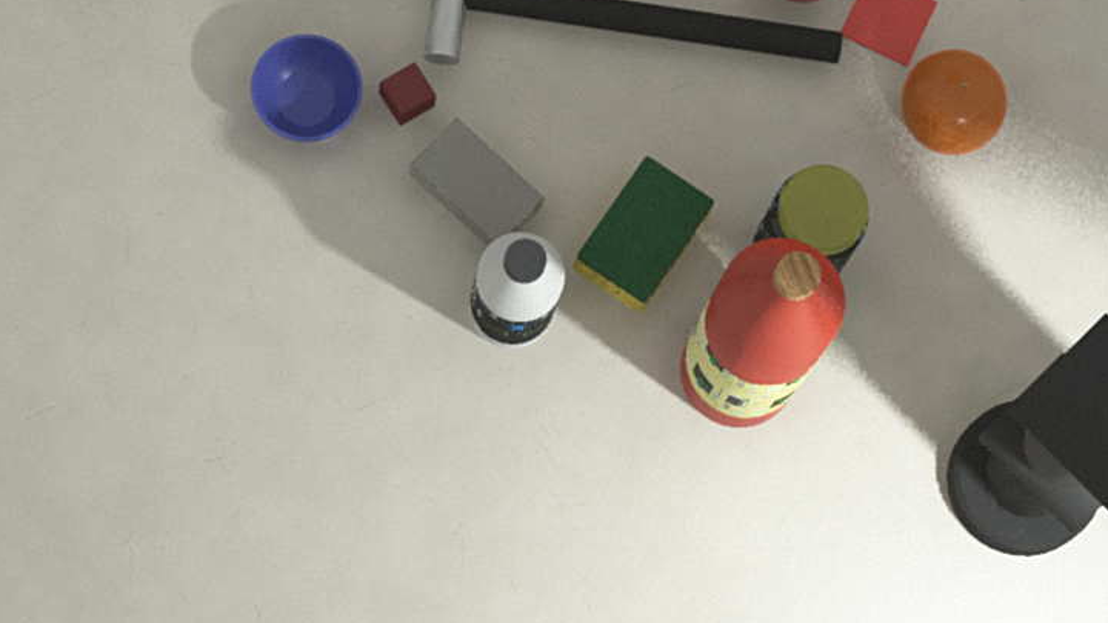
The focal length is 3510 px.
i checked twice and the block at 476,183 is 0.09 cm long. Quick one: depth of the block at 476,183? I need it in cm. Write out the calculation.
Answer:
0.09 cm can't be right, so I'll go by the picture.
True size ≈ 9.2 cm
Opposite edges: (431, 144), (522, 227)
Apparent size = √((522 − 431)² + (227 − 144)²) = 123 px
Distance from the camera = focal length × true size ÷ apparent size = 3510 × 9.2 ÷ 123 = 262.5 cm
